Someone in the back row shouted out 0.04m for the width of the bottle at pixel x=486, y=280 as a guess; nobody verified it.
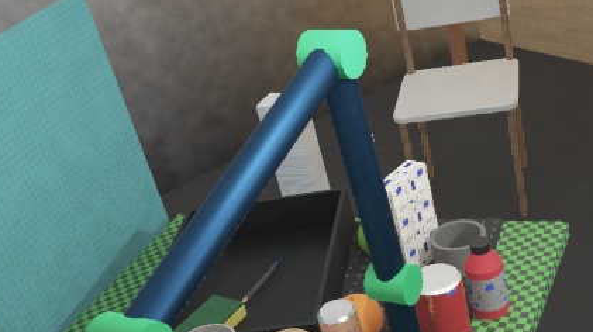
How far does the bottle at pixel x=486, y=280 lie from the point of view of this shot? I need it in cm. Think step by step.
Real span ~ 5.5 cm
Endpoints: (466, 281), (504, 274)
Apparent span = sqrt((504 - 466)**2 + (281 - 274)**2) = 39 px
Focal length ~ 920 px
Distance from the camera = focal length * real span / apparent span = 920 * 5.5 / 39 = 129.7 cm
